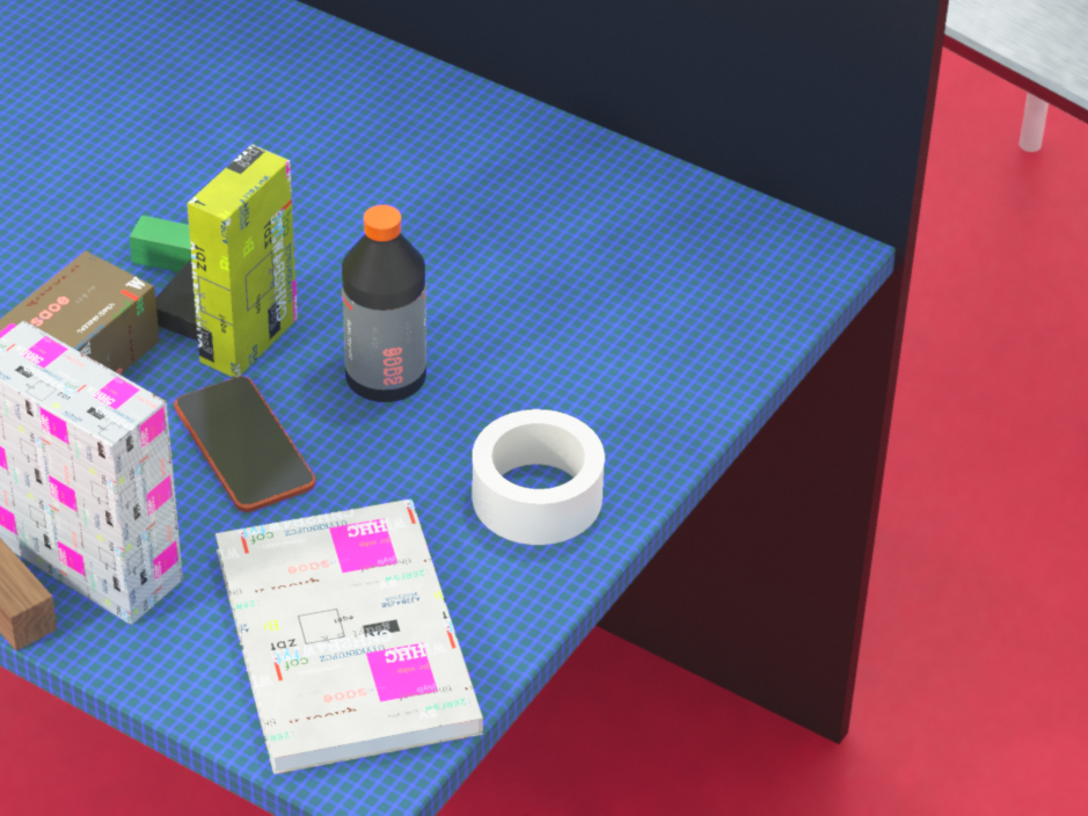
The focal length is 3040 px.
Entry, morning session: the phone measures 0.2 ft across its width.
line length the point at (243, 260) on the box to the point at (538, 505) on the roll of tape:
0.9 ft.
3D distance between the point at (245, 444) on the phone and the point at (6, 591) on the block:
0.7 ft.
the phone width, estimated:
0.2 ft.
